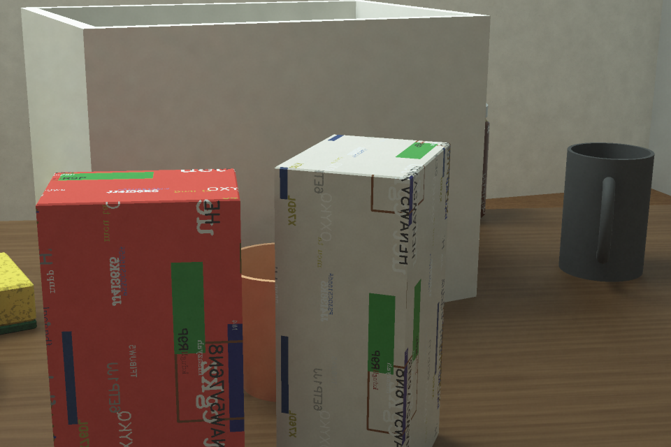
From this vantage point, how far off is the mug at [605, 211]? 0.782 m.
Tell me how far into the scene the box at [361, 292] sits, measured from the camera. 0.47 m.
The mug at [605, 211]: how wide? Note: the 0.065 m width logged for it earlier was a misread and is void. 0.07 m.
